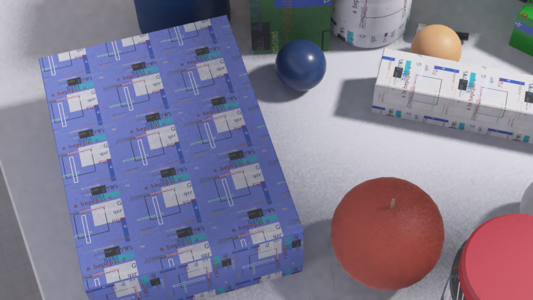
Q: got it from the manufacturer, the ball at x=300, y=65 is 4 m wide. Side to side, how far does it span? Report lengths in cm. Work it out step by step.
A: 4 m can't be right, so I'll go by the picture.
Depth ≈ 76.1 cm
Opposite edges: (275, 65), (326, 65)
Size in pixels = 326 − 275 = 51 px
Focal length ≈ 920 px
Real size = depth × size in pixels ÷ focal length = 76.1 × 51 ÷ 920 = 4.2 cm
